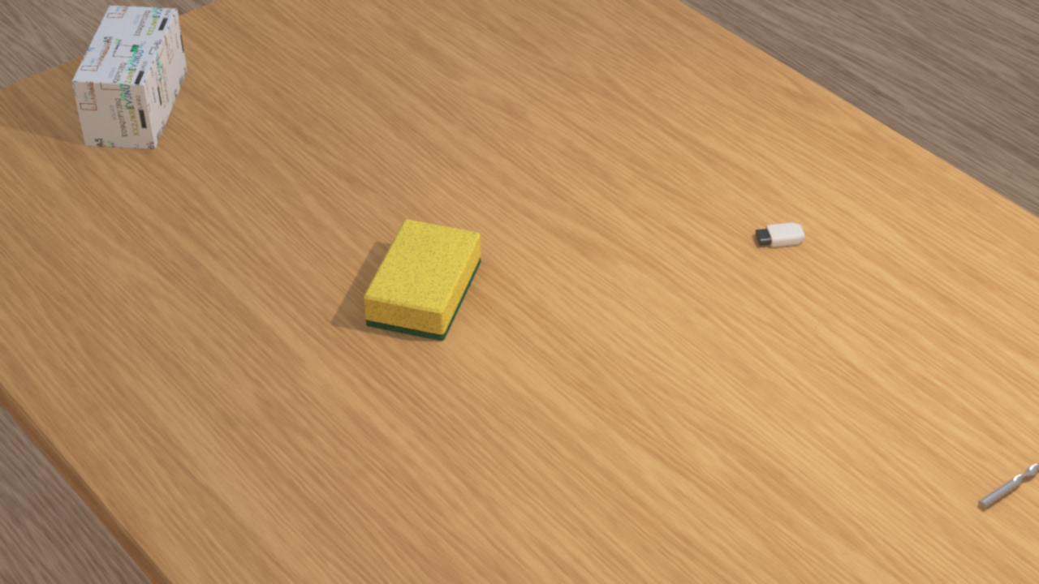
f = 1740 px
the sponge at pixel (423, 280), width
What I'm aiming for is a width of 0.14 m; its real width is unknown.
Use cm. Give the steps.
Distance ≈ 139.5 cm
Endpoints: (382, 260), (463, 298)
Size in pixels = √((463 - 382)² + (298 - 260)²) = 89 px
Physical size = distance · size in pixels / focal length = 139.5 · 89 / 1740 = 7.1 cm
